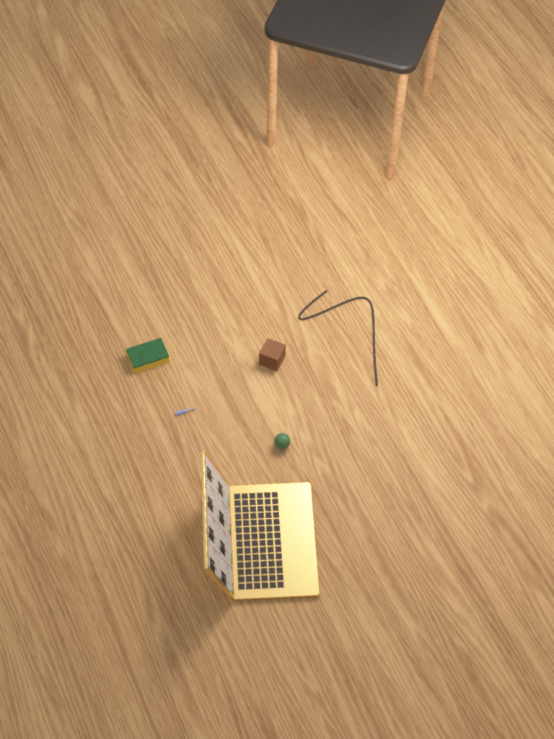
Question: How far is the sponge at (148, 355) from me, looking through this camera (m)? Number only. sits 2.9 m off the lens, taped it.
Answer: 2.9

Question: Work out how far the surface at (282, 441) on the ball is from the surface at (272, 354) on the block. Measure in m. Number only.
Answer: 0.21

